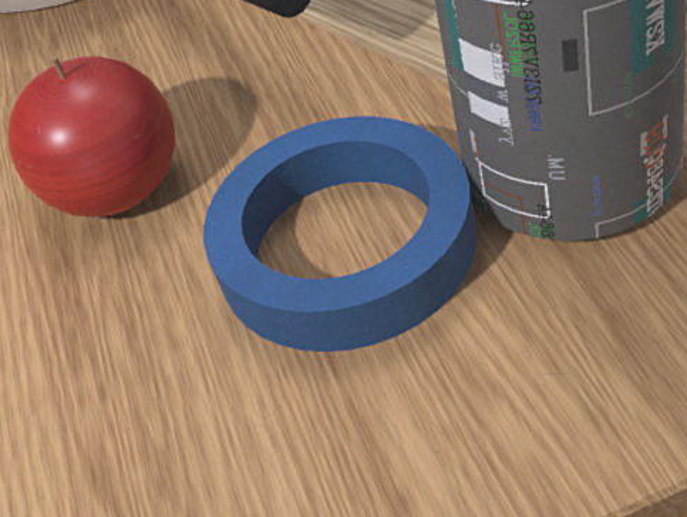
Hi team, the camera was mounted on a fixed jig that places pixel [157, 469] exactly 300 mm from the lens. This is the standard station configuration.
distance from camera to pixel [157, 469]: 300 mm
